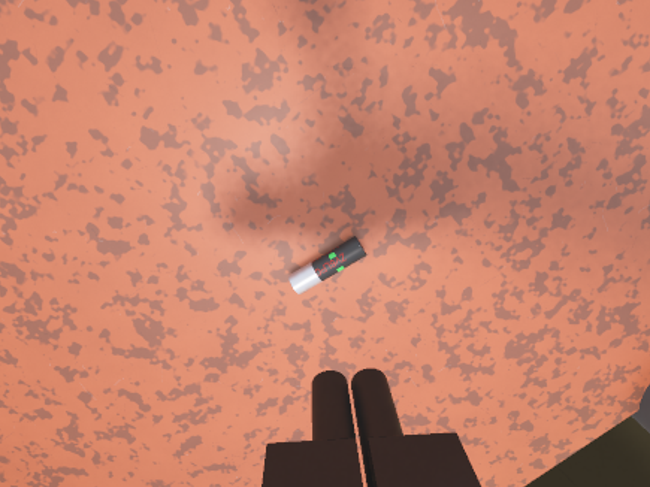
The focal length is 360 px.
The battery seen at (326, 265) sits 222 millimeters from the camera.
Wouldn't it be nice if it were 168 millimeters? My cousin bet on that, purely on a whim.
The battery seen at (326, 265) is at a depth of 222 millimeters.
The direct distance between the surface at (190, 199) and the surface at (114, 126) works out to 57 millimeters.
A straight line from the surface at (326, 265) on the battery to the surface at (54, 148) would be 171 millimeters long.
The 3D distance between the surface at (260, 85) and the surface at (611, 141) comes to 210 millimeters.
